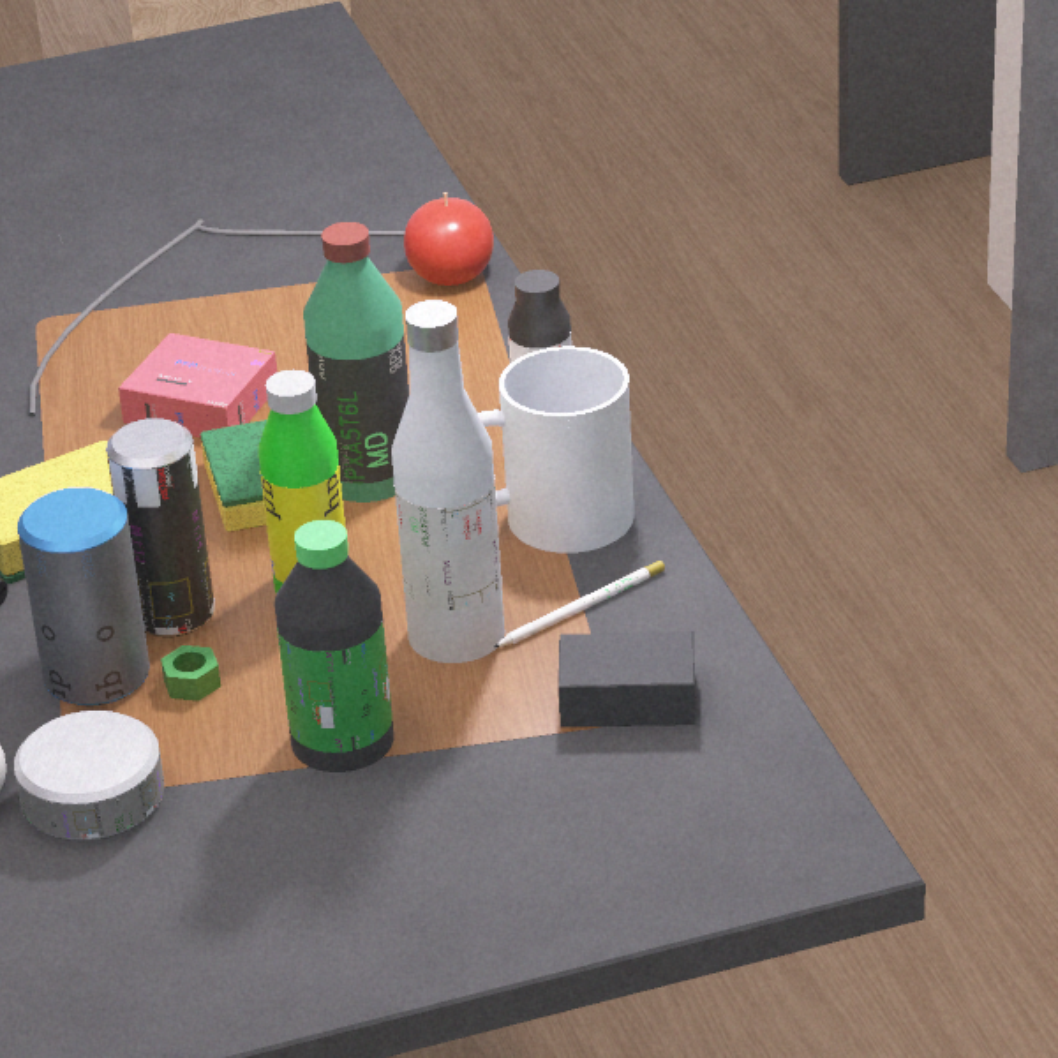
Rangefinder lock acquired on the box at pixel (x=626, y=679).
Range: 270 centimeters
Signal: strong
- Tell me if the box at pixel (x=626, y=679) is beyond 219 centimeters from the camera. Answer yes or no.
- yes
